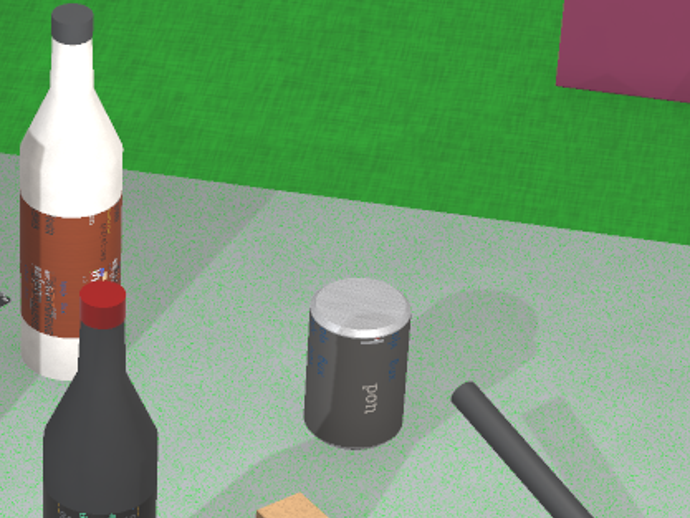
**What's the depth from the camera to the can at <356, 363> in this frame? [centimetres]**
Roughly 259 centimeters.

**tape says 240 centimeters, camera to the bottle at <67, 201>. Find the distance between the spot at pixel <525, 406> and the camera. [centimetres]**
Roughly 249 centimeters.

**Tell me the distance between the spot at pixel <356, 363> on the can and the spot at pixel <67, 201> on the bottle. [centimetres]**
Roughly 22 centimeters.

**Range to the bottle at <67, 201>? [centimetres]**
240 centimeters.

